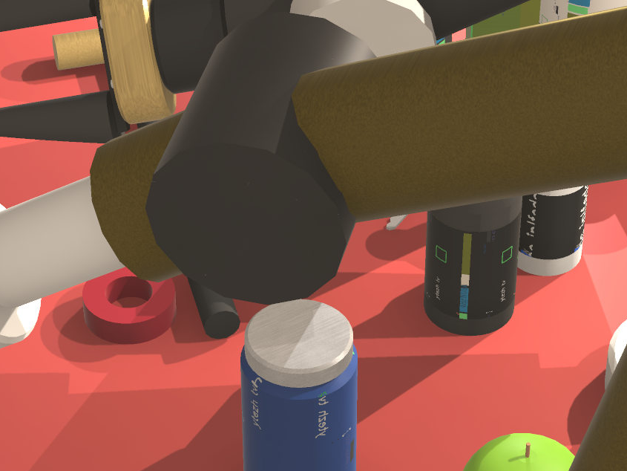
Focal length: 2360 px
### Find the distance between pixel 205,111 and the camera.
92.8 cm

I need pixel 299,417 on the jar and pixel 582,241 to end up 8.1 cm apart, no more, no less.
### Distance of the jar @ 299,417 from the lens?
137.1 cm

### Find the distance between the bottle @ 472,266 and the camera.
154.1 cm

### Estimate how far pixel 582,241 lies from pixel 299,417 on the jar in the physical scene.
33.8 cm

